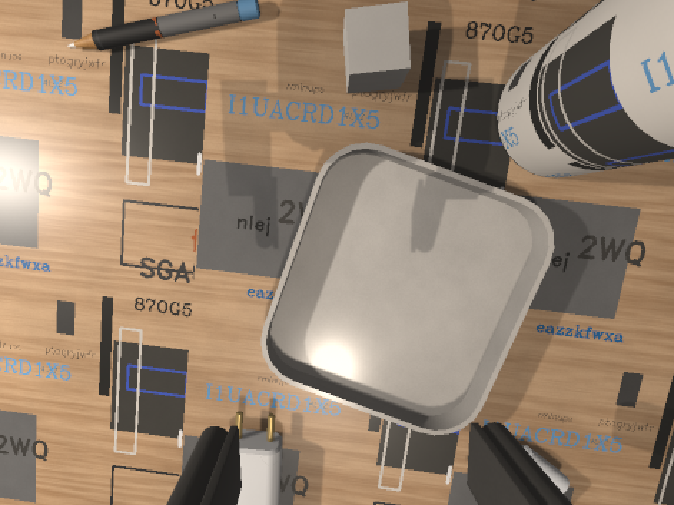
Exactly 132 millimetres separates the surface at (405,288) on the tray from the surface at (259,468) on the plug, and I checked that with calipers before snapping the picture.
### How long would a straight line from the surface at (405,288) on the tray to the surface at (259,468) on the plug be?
132 millimetres

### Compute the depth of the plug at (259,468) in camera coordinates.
209 millimetres

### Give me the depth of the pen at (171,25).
202 millimetres

